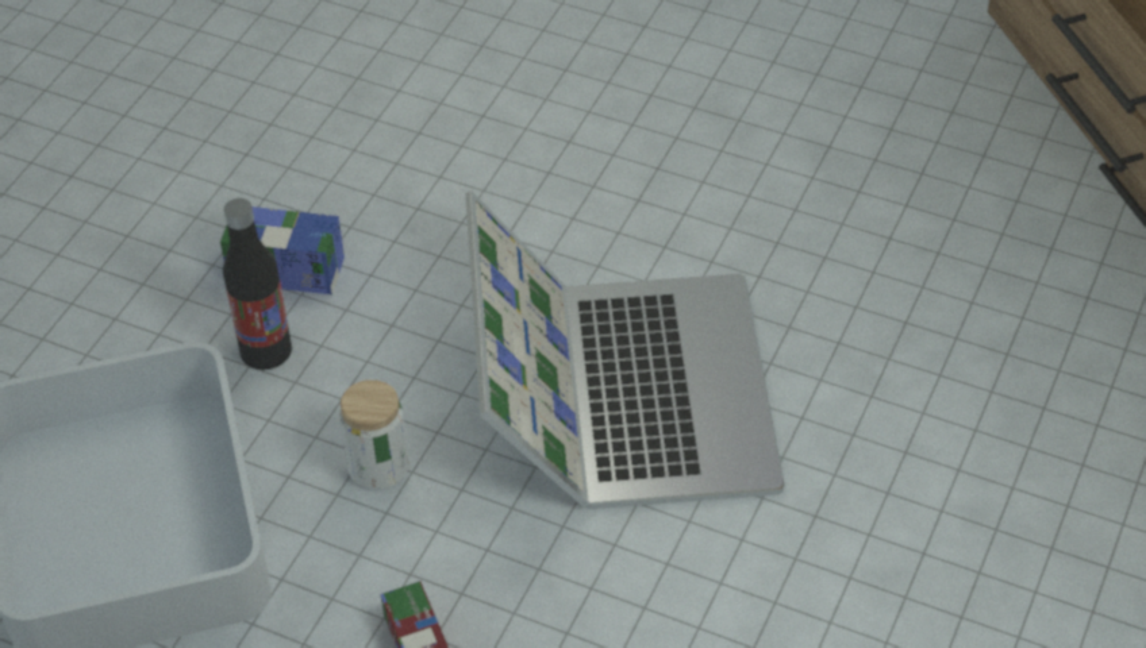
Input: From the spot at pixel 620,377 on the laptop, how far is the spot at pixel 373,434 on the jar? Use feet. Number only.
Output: 1
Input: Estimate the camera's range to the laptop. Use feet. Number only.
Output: 7.6
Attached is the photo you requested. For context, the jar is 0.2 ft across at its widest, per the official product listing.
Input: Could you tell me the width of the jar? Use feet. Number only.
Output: 0.2
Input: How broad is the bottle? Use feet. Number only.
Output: 0.2
